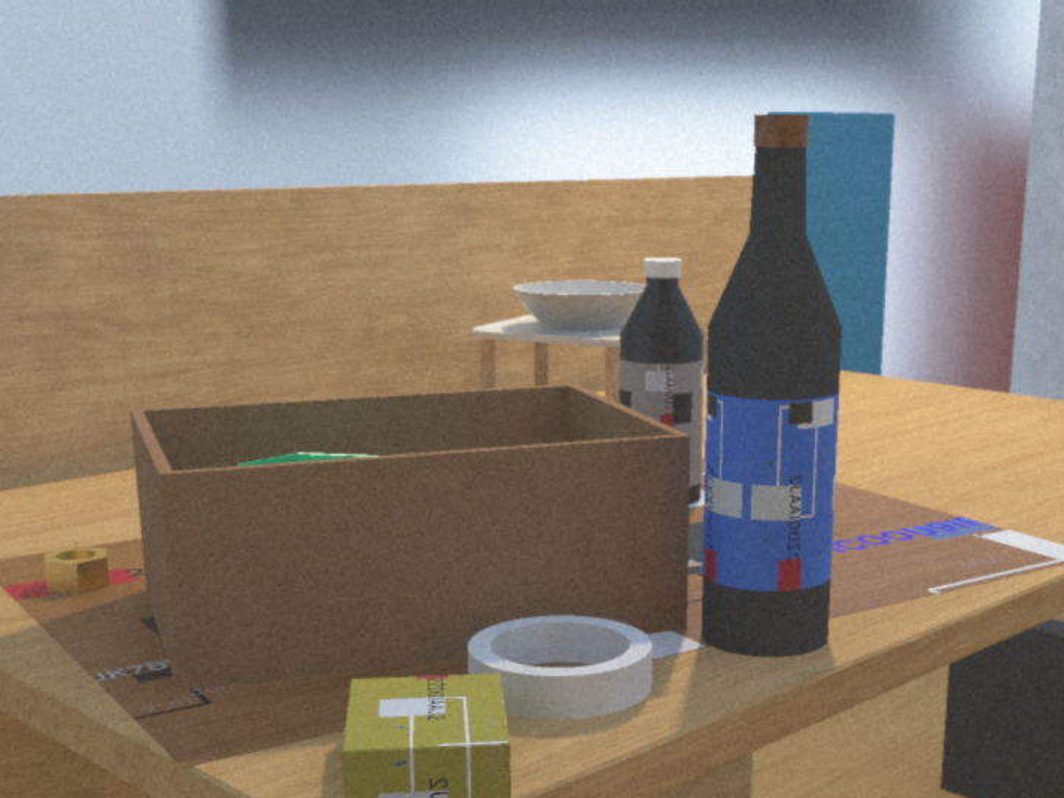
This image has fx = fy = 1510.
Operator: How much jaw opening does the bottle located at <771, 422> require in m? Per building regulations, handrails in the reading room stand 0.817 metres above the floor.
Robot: 0.073 metres
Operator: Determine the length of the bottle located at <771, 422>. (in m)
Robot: 0.3 metres
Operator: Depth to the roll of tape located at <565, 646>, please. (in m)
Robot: 0.862 metres
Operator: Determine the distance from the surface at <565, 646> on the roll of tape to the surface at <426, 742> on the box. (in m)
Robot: 0.195 metres
